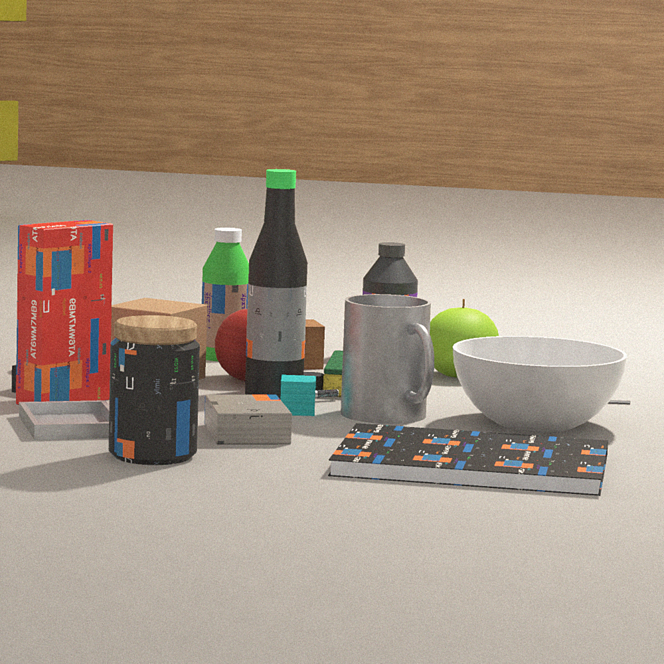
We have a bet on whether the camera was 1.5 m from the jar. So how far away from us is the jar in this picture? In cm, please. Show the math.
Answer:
Real span: about 7.7 cm
Edge pixels: (110, 389), (198, 391)
Span in pixels = sqrt((198 - 110)^2 + (391 - 389)^2) = 88 px
Focal length: about 2160 px
Distance from the camera = focal length * real span / span in pixels = 2160 * 7.7 / 88 = 189.0 cm
